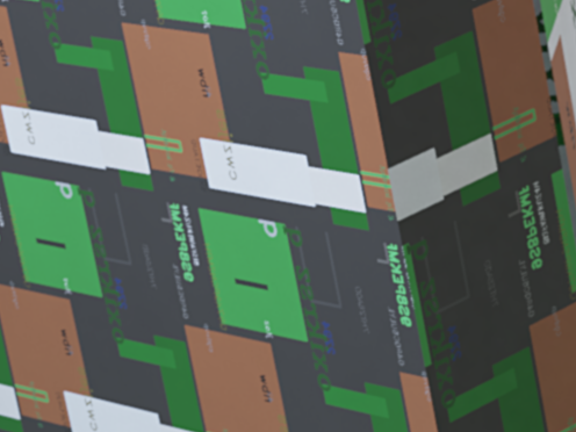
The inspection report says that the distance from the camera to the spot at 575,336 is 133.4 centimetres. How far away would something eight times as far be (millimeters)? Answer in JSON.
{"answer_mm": 10672}
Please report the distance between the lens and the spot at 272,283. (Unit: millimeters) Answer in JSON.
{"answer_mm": 1337}
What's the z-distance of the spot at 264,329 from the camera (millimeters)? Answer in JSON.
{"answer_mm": 1349}
